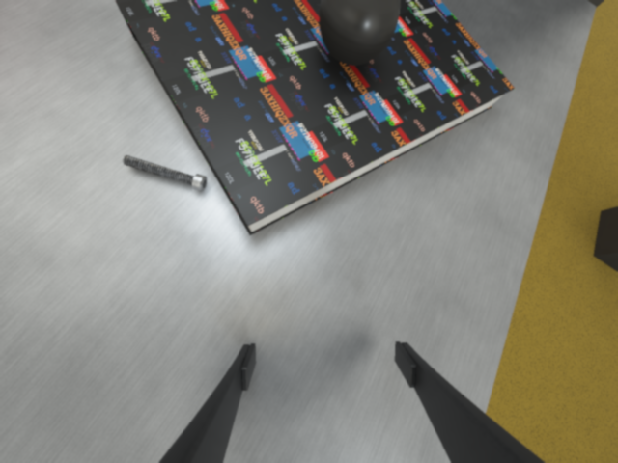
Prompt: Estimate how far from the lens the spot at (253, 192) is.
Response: 12 centimetres

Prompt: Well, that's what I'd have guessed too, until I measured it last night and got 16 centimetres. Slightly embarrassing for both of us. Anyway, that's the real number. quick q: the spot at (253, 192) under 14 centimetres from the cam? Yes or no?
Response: no

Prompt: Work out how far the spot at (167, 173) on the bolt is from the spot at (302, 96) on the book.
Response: 12 centimetres

